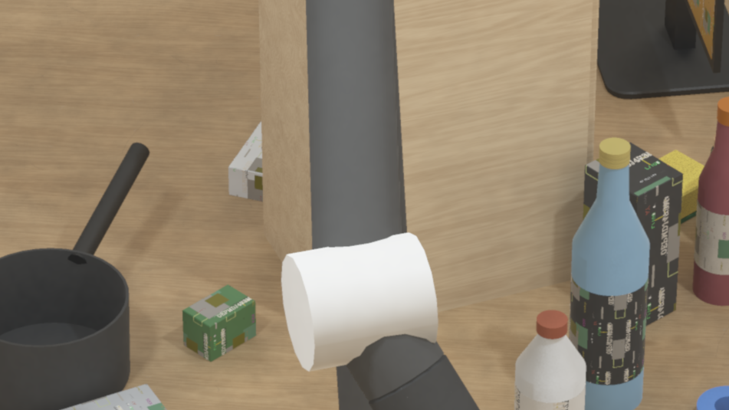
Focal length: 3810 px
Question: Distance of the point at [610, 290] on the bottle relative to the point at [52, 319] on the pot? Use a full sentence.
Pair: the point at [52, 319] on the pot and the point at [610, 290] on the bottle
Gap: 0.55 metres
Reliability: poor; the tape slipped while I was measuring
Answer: The straight-line distance between the point at [52, 319] on the pot and the point at [610, 290] on the bottle is 0.6 metres.

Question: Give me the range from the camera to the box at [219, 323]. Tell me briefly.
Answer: The box at [219, 323] sits 3.88 metres from the camera.

